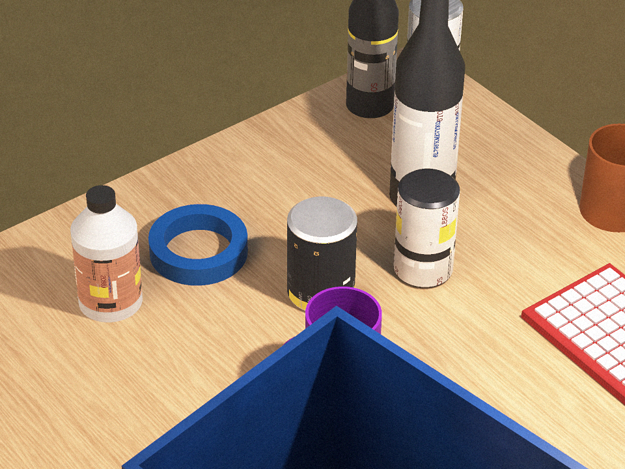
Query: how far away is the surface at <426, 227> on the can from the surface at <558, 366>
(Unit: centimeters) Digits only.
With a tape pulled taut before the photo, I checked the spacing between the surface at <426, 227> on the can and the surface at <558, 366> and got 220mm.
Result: 22
